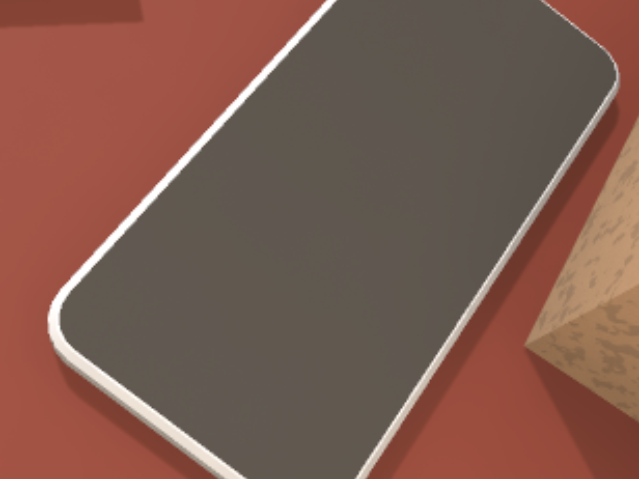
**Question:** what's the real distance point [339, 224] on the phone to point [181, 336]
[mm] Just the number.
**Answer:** 42

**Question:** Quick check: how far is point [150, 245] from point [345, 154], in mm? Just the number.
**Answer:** 48

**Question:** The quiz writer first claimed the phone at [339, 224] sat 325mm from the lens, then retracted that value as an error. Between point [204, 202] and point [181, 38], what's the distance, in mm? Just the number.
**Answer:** 45

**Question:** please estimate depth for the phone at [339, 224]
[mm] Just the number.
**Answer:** 192

